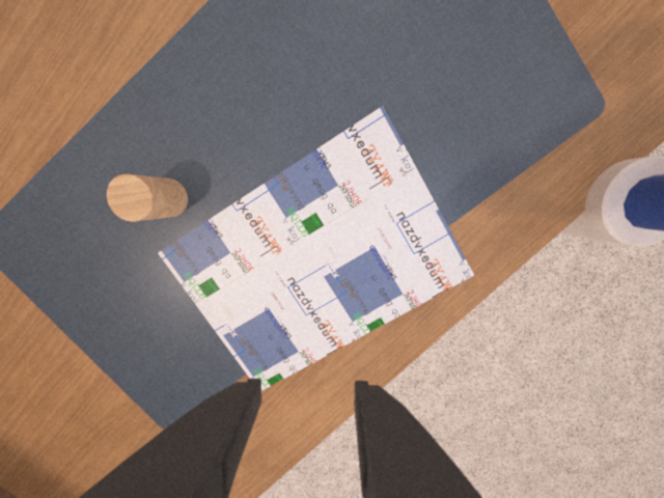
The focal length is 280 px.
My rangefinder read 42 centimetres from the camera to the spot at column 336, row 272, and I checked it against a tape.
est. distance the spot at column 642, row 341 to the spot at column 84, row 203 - 217 centimetres.
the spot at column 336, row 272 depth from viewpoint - 42 centimetres.
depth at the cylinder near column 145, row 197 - 33 centimetres.
